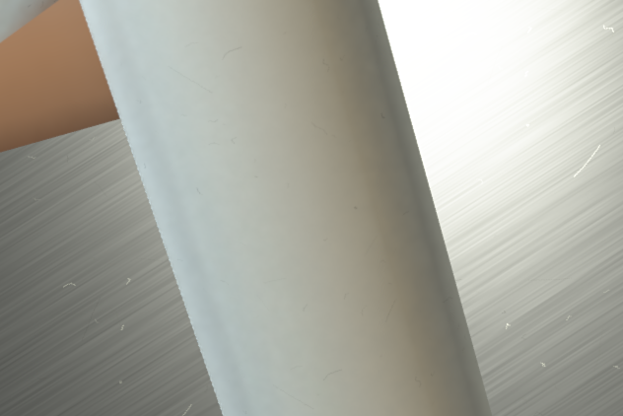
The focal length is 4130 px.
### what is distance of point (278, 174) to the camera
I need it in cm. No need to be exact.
Approximately 110 centimetres.

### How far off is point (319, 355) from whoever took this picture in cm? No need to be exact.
116 centimetres, roughly.

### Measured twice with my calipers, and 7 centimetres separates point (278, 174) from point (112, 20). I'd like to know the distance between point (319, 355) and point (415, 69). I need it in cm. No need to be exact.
Straight line: 60 centimetres.

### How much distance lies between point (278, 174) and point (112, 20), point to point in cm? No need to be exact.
From what you told me, 7 centimetres.

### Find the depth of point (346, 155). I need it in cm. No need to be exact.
119 centimetres from the camera.

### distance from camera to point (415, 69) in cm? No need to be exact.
The depth is 183 centimetres.

